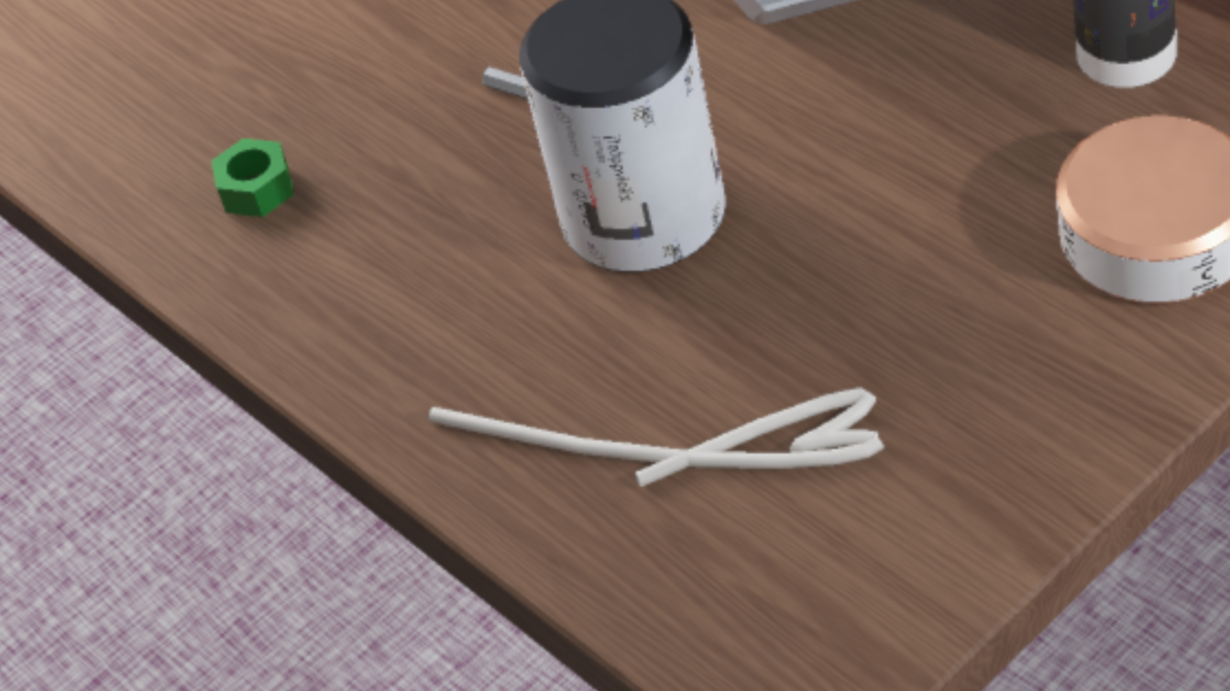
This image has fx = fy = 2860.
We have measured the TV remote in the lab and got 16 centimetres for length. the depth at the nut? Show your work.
Physical size: about 3.1 cm
Opposite edges: (219, 189), (286, 167)
Size in the image = sqrt((286 - 219)^2 + (189 - 167)^2) = 71 px
Depth = focal length * physical size / size in the image = 2860 * 3.1 / 71 = 124.9 cm
